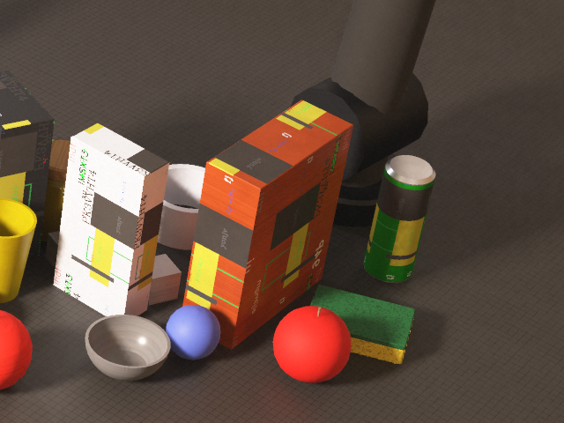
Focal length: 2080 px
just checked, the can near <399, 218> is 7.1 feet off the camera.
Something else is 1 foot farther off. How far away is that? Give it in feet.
8.1 feet.
